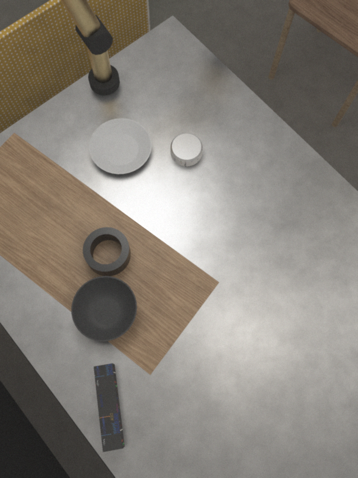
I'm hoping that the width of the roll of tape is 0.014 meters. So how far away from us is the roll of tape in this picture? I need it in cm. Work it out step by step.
True span ≈ 10.9 cm
Edges: (88, 264), (126, 238)
Span in pixels = sqrt((126 - 88)^2 + (264 - 238)^2) = 46 px
Focal length ≈ 470 px
Depth = focal length * true span / span in pixels = 470 * 10.9 / 46 = 111.4 cm
